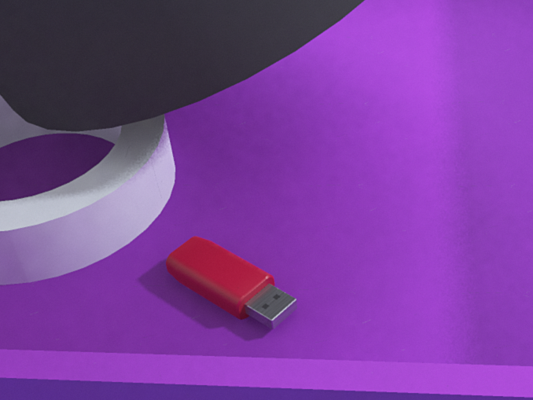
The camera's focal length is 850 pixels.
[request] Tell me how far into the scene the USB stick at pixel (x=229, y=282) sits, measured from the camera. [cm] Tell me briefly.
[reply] 27.4 centimeters.
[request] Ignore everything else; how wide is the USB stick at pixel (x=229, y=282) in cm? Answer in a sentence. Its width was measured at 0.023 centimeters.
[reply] I think there's been a mix-up: it looks like 1.8 centimeters, not 0.023 centimeters.
